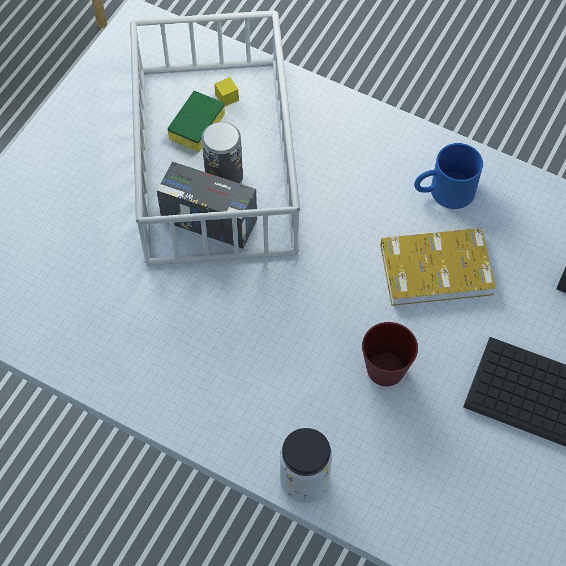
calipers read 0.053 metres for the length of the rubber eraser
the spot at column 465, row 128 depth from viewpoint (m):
3
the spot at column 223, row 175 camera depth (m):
2
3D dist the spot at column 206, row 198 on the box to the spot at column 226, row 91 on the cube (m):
0.3
